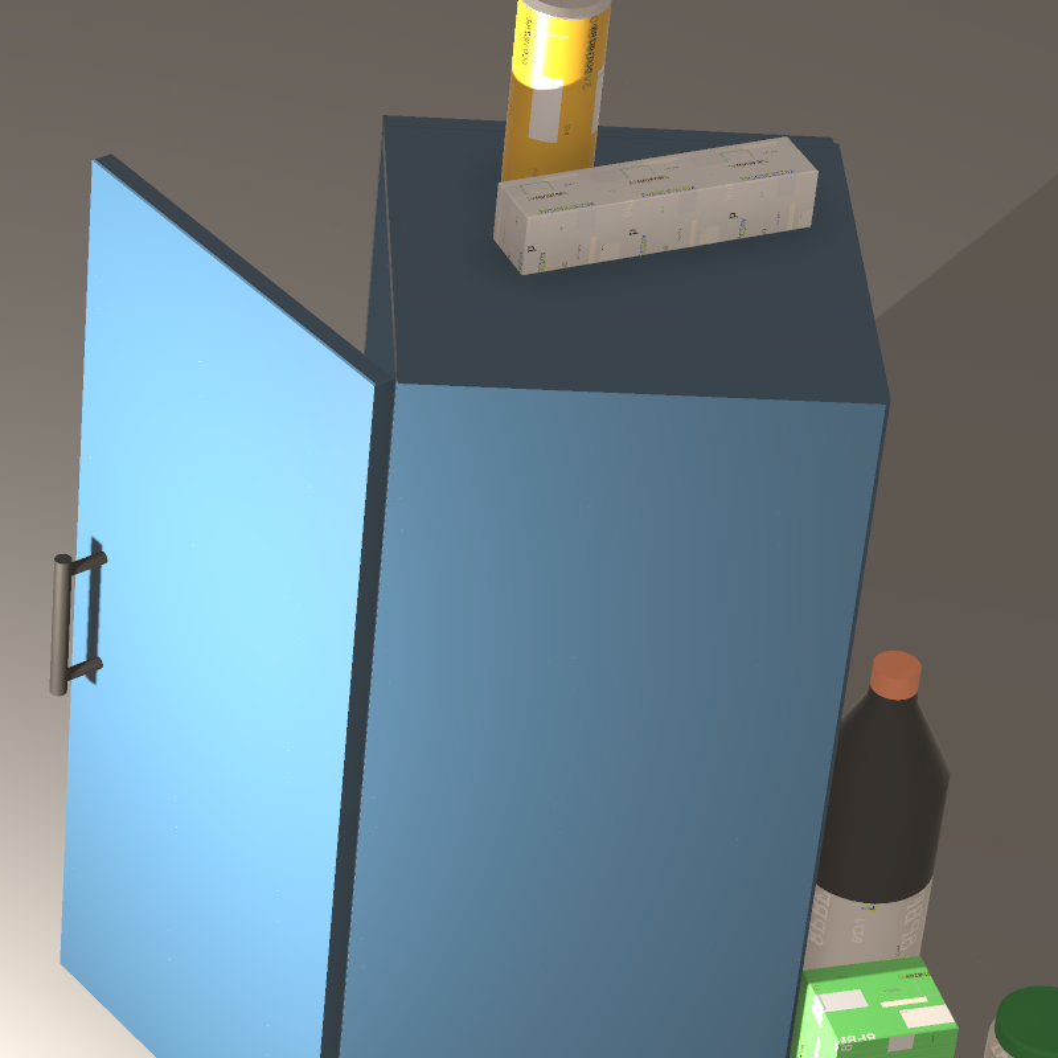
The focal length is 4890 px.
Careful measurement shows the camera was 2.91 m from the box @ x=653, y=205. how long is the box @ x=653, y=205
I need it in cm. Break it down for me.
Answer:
Depth ≈ 291.0 cm (given)
Endpoints: (494, 231), (816, 177)
Span in pixels = √((816 − 494)² + (231 − 177)²) = 326 px
Actual span = depth × span in pixels / focal length = 291.0 × 326 / 4890 = 19.4 cm
